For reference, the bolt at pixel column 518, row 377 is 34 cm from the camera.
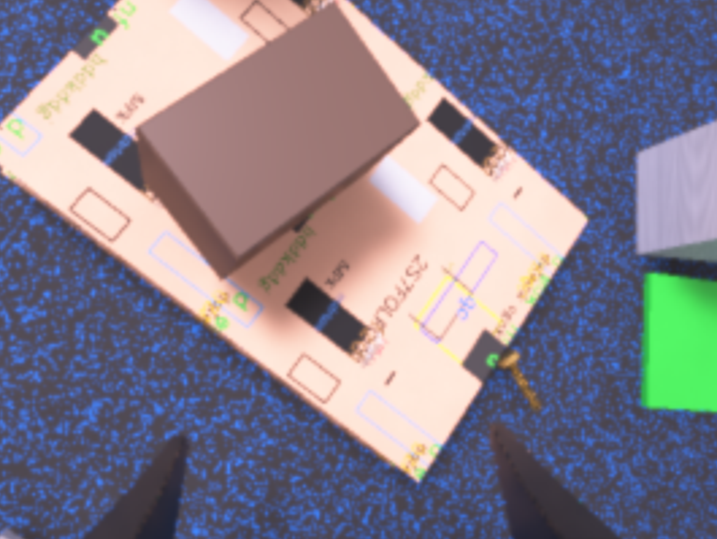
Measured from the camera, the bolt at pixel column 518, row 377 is 34 cm away.
